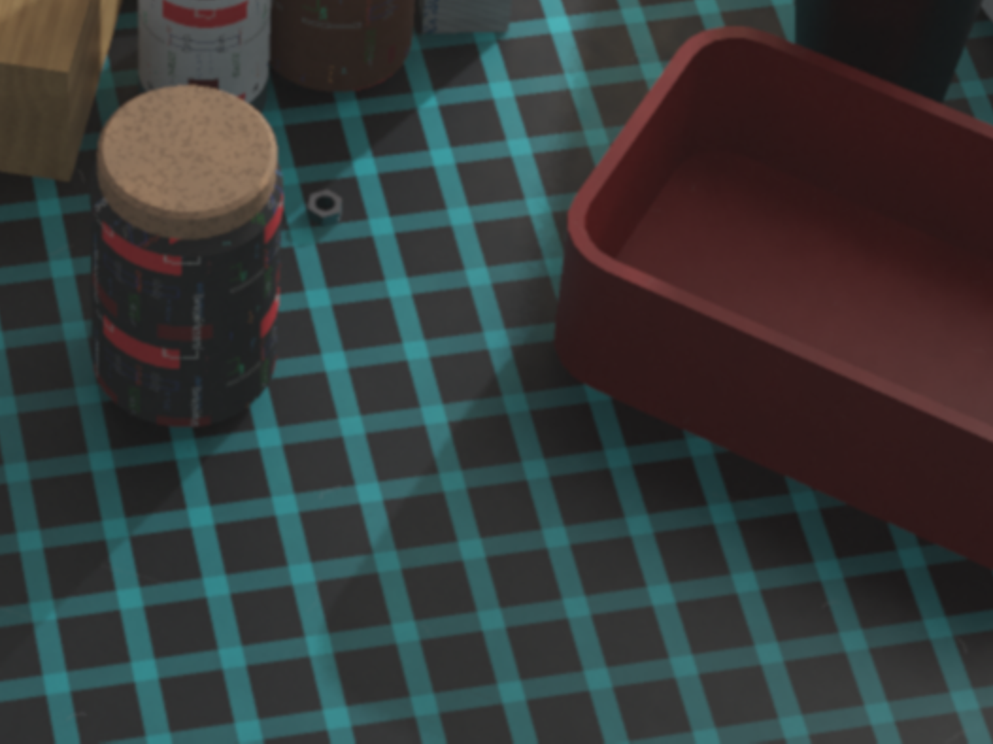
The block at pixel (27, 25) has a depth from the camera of 163 centimeters.
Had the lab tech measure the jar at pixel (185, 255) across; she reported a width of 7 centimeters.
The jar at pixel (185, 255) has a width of 7 centimeters.
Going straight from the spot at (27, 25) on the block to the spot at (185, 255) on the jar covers 17 centimeters.
